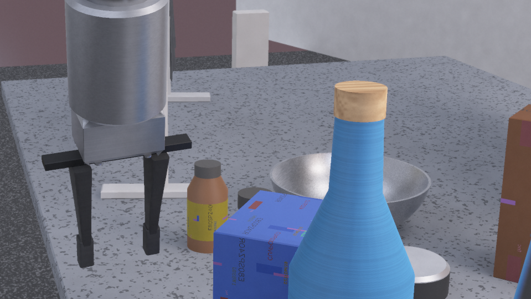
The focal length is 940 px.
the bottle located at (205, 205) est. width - 45 mm
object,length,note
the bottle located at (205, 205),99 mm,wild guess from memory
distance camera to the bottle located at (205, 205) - 1039 mm
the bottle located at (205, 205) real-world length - 106 mm
